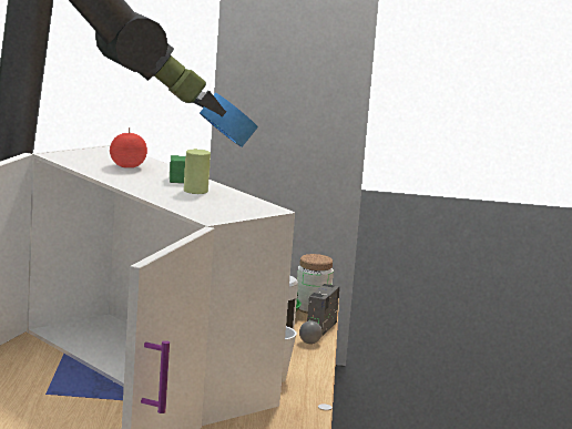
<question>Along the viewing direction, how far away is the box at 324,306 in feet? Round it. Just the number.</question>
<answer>9</answer>
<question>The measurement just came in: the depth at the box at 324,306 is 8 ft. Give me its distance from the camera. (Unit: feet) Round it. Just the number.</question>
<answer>8</answer>
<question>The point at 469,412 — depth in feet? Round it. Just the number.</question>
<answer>14</answer>
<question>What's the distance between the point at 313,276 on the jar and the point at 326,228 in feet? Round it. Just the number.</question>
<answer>6</answer>
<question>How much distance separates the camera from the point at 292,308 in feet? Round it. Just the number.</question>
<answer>8</answer>
